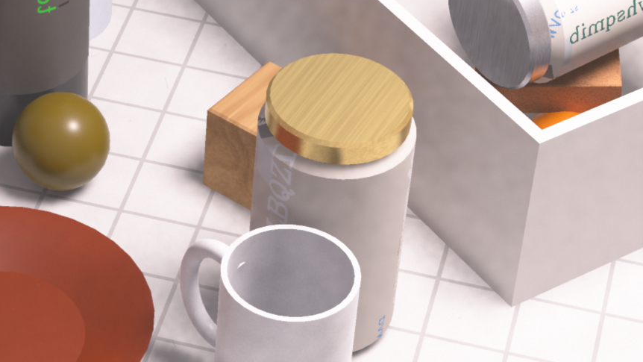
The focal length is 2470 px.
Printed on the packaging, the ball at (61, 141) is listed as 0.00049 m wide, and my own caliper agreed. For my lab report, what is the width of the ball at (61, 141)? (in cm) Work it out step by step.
0.00049 m can't be right, so I'll go by the picture.
Distance: about 141.2 cm
Opposite edges: (13, 141), (110, 141)
Apparent span = 110 - 13 = 97 px
Physical span = distance * apparent span / focal length = 141.2 * 97 / 2470 = 5.5 cm
